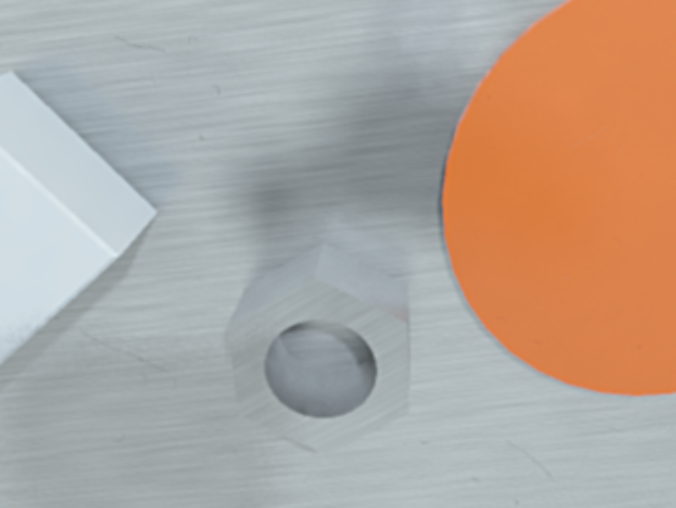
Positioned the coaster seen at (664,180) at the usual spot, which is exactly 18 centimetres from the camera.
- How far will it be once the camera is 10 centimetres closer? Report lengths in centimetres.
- 8 centimetres
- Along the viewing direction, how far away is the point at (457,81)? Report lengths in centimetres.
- 18.1 centimetres
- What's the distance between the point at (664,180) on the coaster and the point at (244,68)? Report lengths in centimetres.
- 9.4 centimetres
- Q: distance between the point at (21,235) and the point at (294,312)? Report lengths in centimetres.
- 5.5 centimetres
